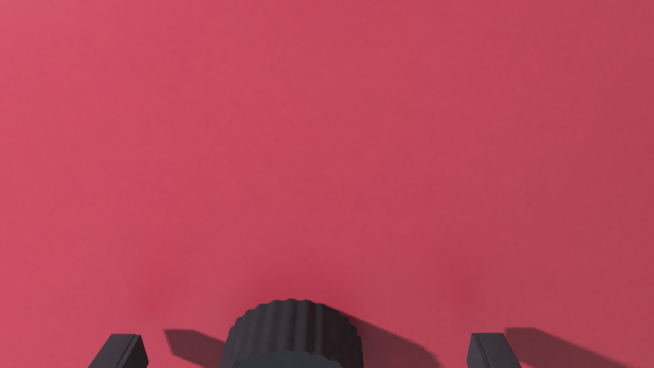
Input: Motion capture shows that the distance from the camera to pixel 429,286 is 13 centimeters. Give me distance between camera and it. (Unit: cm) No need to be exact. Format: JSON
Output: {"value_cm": 13}
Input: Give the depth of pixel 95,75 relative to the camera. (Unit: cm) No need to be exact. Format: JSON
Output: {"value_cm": 10}
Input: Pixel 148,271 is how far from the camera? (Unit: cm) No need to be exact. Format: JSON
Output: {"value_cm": 13}
